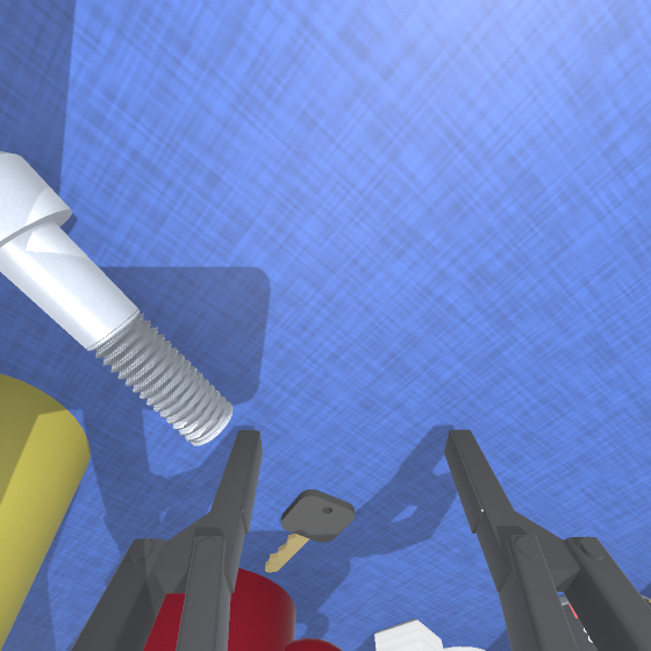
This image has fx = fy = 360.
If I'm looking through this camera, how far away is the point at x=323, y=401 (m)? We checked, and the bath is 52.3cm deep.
0.121
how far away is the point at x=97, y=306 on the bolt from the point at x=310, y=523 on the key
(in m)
0.115
